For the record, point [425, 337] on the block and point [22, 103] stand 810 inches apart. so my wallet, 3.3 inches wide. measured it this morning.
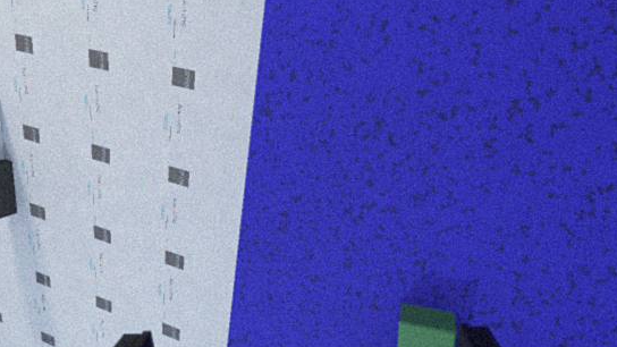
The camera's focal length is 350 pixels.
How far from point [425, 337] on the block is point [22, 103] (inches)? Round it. It looks closer to 52 inches, so I'd double-check that 810 inches.
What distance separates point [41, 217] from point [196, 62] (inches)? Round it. 32 inches
